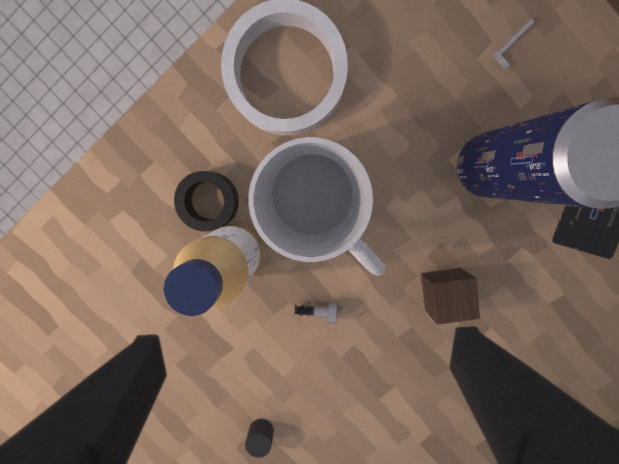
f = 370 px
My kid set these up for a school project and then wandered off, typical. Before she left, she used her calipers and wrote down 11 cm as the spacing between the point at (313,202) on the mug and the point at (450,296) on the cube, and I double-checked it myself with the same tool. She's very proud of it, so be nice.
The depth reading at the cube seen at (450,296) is 24 cm.
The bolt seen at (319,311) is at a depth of 26 cm.
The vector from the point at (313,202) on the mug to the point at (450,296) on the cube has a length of 11 cm.
